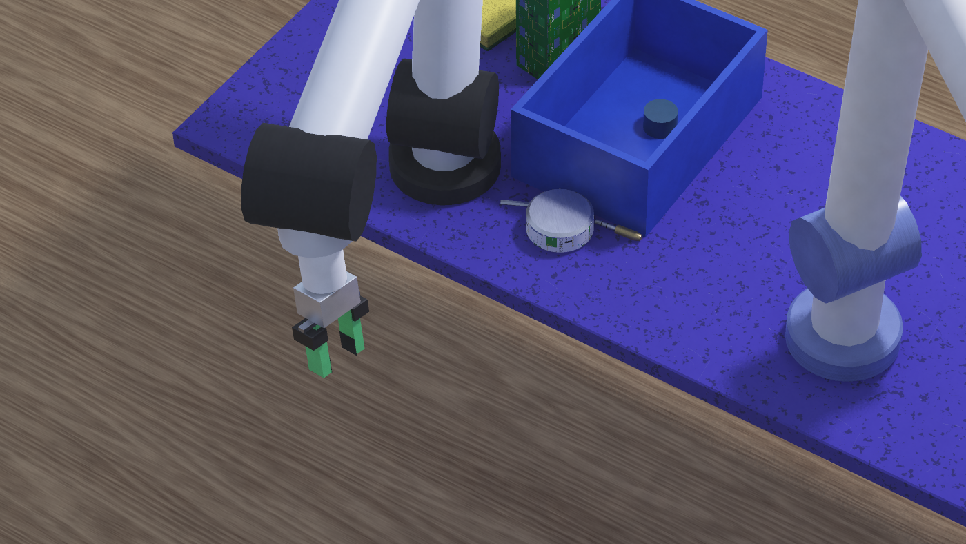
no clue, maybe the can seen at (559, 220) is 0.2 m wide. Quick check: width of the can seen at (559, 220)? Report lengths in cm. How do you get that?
Distance from the camera ~ 328.1 cm
Endpoints: (526, 220), (593, 220)
Span in pixels = 593 - 526 = 67 px
Focal length ~ 2640 px
Real span = distance from the camera * span in pixels / focal length = 328.1 * 67 / 2640 = 8.3 cm
